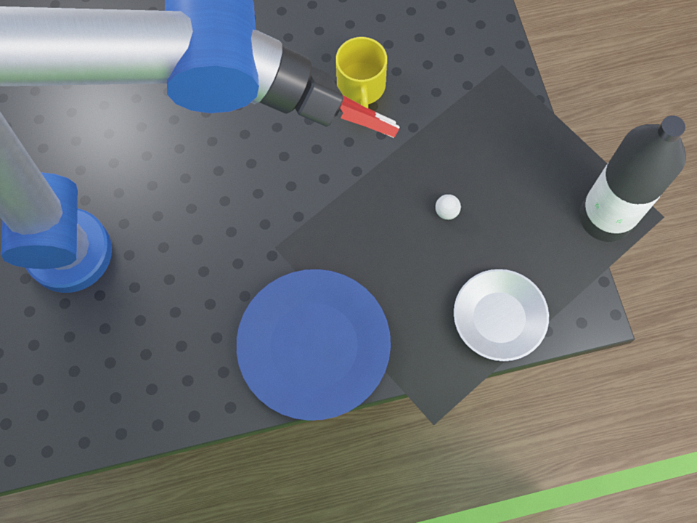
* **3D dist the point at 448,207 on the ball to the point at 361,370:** 292 mm.
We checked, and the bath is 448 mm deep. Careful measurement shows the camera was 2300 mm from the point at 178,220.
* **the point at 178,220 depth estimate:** 2300 mm.
